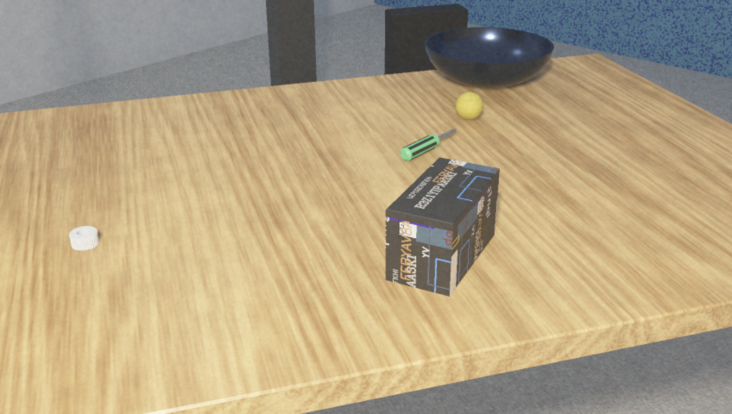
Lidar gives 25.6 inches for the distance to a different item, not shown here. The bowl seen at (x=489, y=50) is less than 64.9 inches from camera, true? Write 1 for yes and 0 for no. 1
